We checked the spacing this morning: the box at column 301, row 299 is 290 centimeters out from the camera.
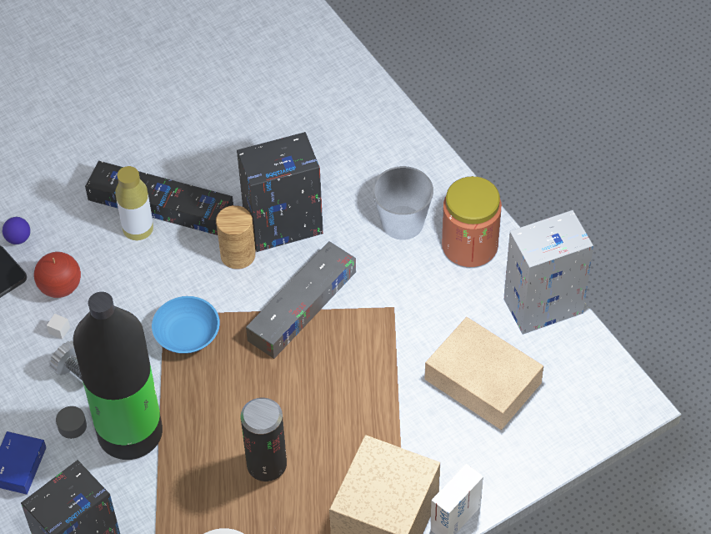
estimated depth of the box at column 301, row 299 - 290 centimeters
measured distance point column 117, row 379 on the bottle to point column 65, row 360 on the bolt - 27 centimeters
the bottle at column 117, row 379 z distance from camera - 261 centimeters
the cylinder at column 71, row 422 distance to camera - 281 centimeters
